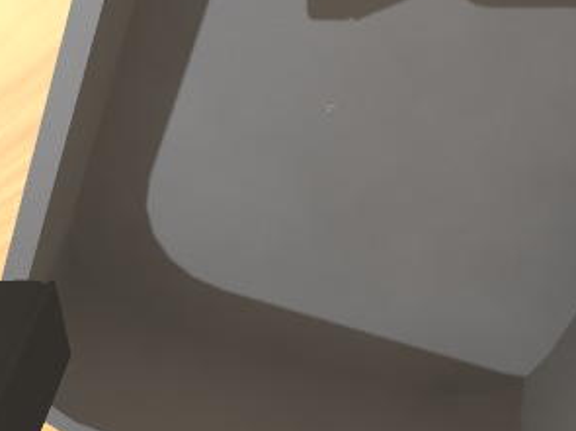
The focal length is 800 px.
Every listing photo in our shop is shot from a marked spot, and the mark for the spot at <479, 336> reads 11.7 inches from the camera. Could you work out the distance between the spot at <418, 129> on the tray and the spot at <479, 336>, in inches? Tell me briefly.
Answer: It comes to 3.6 inches.
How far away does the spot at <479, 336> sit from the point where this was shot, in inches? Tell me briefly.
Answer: No need to estimate: it's 11.7 inches.
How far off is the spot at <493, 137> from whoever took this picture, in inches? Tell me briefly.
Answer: The depth is 9.8 inches.
